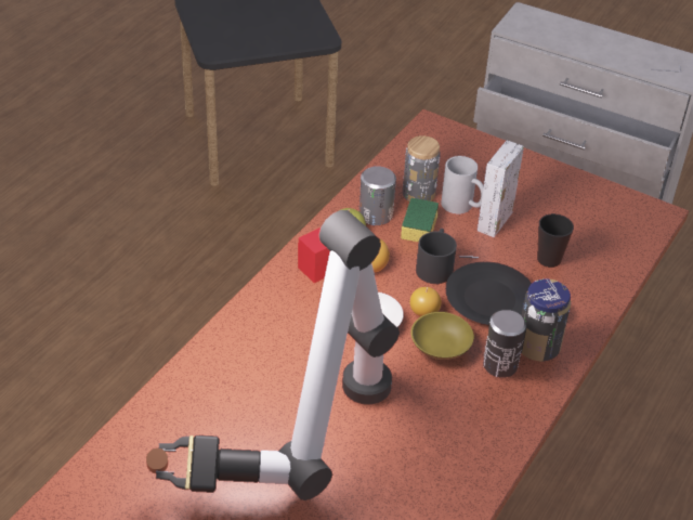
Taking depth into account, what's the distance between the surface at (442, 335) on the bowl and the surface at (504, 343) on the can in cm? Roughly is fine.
approximately 17 centimetres
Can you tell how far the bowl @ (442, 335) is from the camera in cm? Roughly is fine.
approximately 233 centimetres
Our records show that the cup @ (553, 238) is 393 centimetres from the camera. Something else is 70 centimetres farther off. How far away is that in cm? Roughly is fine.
463 centimetres
